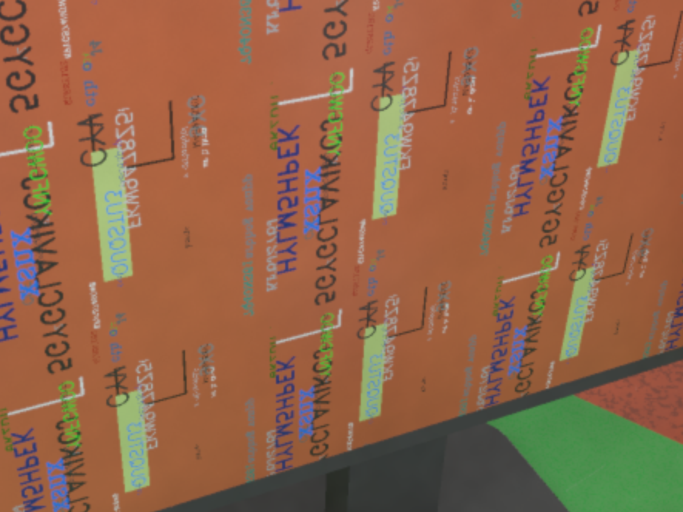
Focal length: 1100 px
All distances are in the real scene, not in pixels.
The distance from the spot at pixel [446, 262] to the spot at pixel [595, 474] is 25.1 centimeters.
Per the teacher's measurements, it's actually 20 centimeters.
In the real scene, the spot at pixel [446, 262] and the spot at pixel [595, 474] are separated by 20 centimeters, point to point.
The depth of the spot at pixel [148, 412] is 35.9 centimeters.
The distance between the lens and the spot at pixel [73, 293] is 32.1 centimeters.
